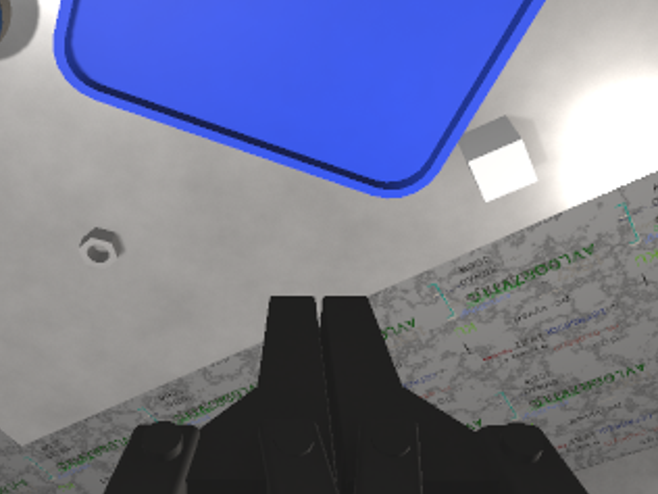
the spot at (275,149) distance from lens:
42.6 centimeters.
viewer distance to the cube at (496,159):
41.4 centimeters.
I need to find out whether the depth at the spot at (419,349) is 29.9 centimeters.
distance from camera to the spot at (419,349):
144.2 centimeters.
